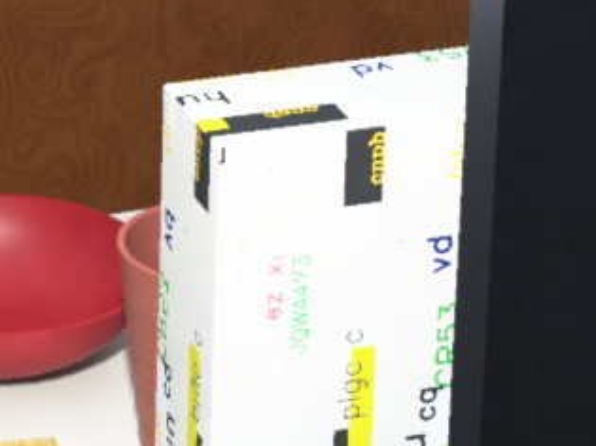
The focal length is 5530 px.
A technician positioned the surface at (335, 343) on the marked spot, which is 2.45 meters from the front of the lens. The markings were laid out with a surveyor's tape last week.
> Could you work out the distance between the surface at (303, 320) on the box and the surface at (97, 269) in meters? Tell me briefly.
I get 0.34 meters.
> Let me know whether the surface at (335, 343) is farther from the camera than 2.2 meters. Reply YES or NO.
YES
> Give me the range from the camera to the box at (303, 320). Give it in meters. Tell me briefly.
That's 2.44 meters.
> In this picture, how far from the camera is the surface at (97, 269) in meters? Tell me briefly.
2.77 meters.
